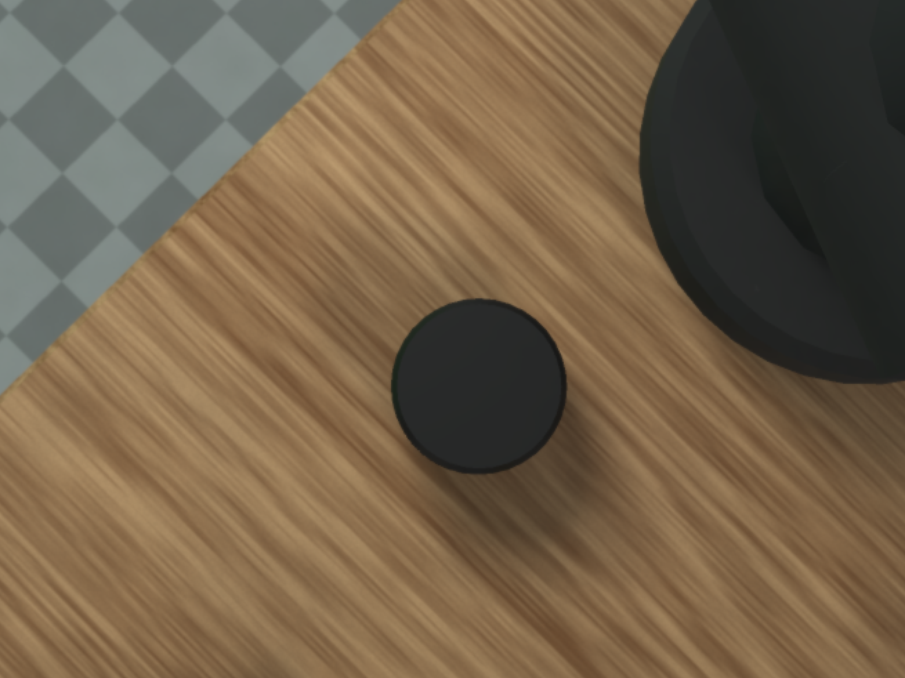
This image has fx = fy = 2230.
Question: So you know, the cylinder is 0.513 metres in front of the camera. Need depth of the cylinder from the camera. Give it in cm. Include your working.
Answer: Depth ≈ 51.3 cm (your figure)
Answer: 51.3 cm
